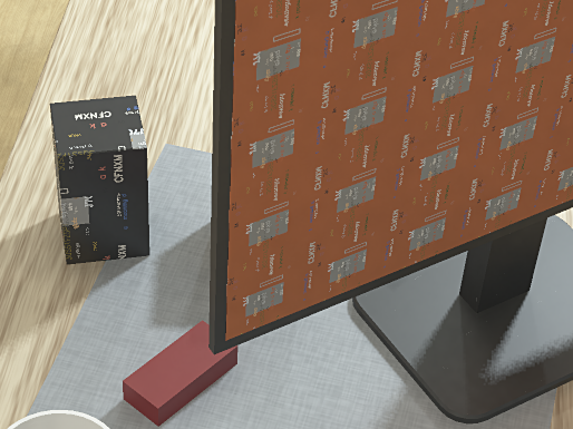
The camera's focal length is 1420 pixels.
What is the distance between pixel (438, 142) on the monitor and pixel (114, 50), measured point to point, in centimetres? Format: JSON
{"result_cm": 54.2}
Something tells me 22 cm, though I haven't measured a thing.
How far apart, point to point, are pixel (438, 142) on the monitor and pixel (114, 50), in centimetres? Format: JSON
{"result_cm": 54.2}
